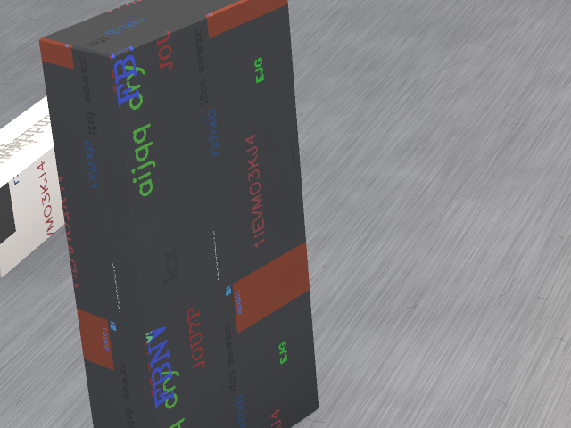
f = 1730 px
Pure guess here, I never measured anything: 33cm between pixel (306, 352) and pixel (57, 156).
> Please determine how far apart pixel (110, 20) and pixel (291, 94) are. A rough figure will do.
8cm
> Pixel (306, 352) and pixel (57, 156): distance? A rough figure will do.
14cm
